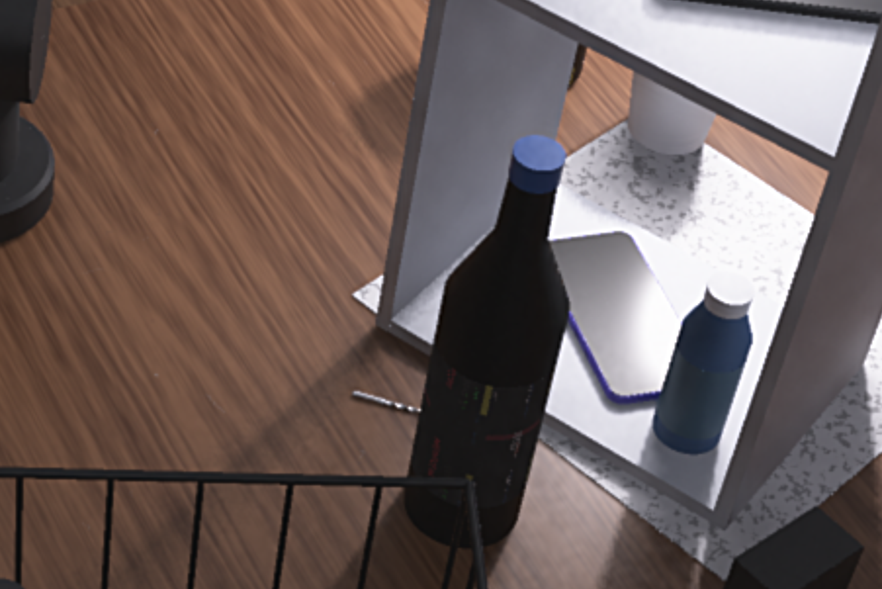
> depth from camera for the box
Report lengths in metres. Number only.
1.41
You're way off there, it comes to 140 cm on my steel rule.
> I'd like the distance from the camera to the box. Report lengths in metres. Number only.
1.4
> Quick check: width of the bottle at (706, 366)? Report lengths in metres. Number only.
0.05
